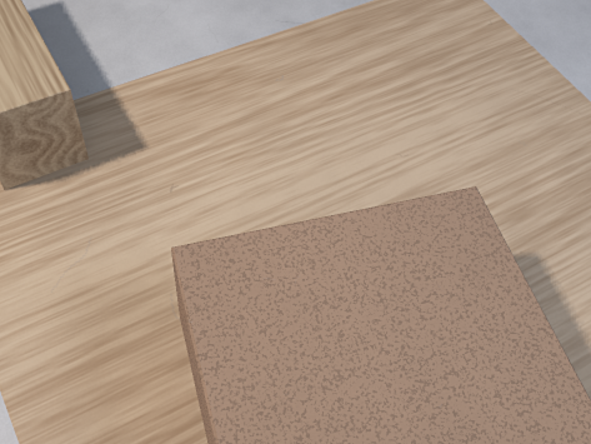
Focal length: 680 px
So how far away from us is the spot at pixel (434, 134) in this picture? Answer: 13 inches
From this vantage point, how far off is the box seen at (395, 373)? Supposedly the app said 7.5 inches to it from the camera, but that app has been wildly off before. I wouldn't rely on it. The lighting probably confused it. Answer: 8 inches
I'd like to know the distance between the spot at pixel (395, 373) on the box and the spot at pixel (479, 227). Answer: 2.5 inches
